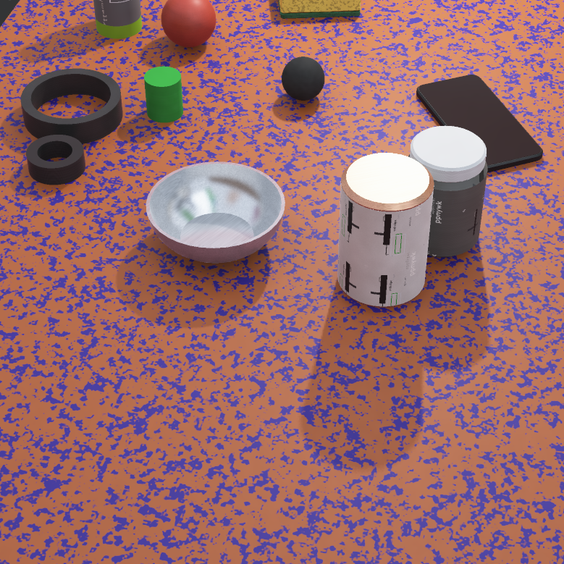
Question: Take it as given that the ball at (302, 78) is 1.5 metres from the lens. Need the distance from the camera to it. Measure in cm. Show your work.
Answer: Depth ~ 150.0 cm (your figure)
Answer: 150.0 cm
